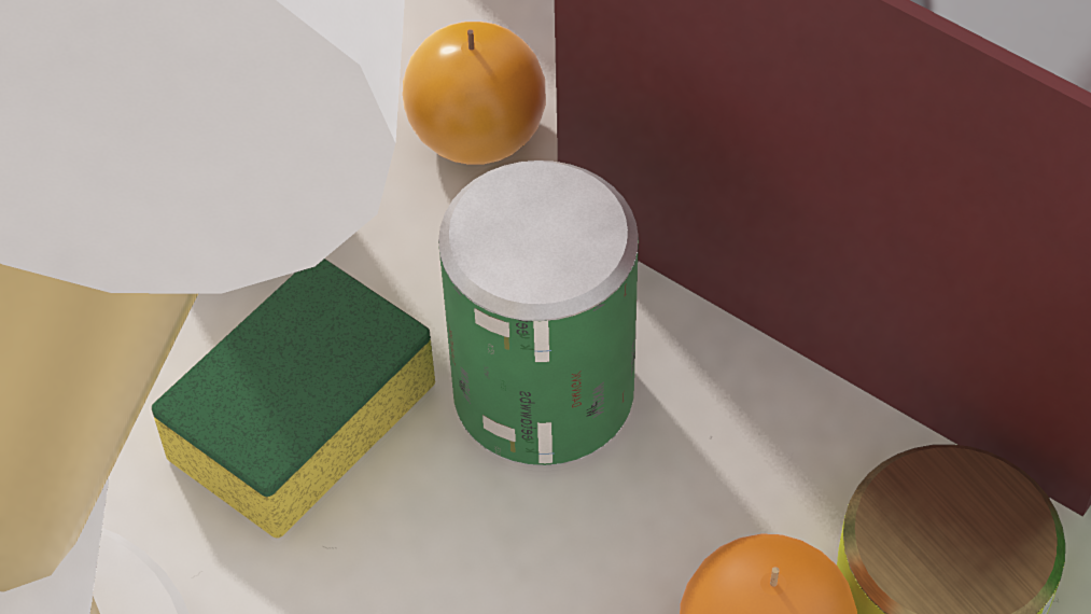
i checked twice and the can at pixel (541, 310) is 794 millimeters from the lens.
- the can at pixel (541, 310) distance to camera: 794 millimeters
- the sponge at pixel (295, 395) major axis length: 102 millimeters
